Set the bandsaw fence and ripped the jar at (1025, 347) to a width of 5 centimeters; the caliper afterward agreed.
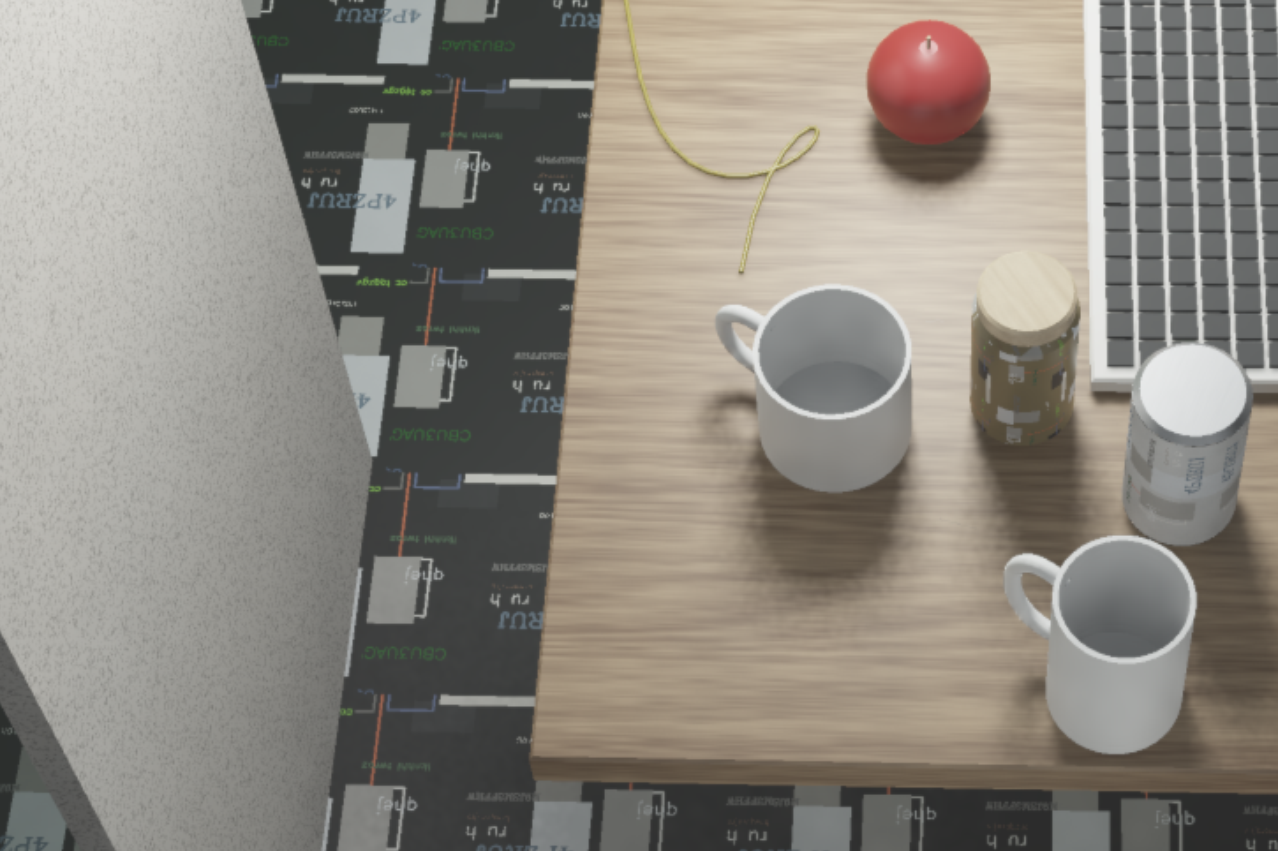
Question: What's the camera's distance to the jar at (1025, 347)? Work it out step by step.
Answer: True size = 5.0 cm (given)
Edge pixels: (972, 347), (1076, 350)
Size in pixels = sqrt((1076 - 972)**2 + (350 - 347)**2) = 104 px
Focal length ~ 3300 px
Distance from the camera = focal length * true size / size in pixels = 3300 * 5.0 / 104 = 158.7 cm
